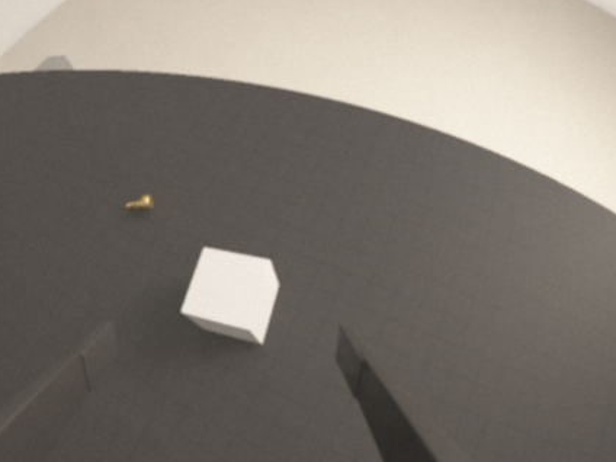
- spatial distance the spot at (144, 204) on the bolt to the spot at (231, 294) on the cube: 16 cm.
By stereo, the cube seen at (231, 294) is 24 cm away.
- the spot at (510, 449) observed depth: 22 cm.
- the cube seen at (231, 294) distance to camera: 24 cm.
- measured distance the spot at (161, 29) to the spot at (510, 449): 283 cm.
